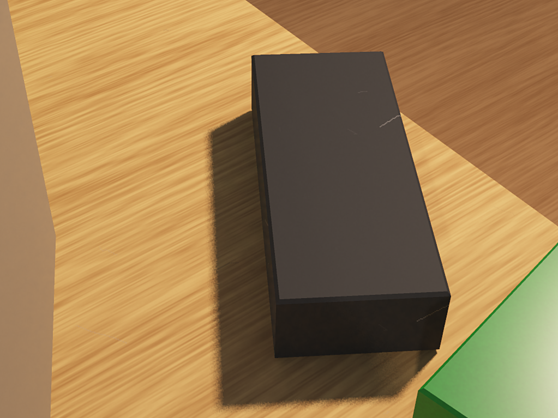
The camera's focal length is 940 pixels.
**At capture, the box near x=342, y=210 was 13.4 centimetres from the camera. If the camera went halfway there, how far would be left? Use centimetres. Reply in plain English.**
It works out to 6.7 centimetres.

